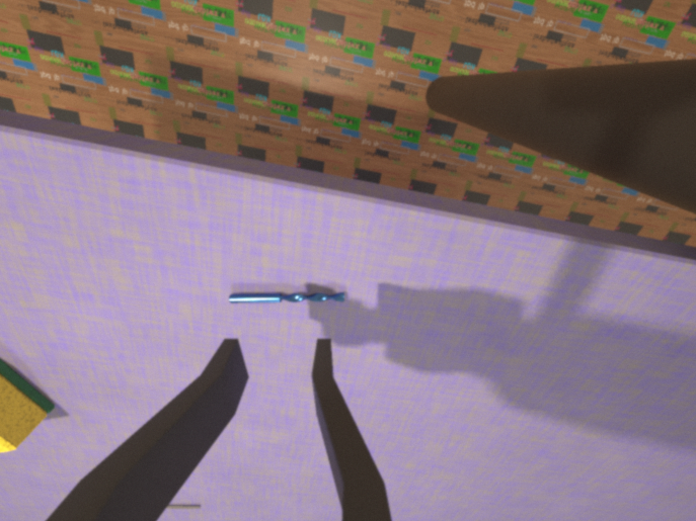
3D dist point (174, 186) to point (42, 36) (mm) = 1138
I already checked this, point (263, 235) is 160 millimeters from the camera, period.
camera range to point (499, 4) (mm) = 751
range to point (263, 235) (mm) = 160
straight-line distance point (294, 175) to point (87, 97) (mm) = 1115
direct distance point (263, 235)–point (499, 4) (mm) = 955
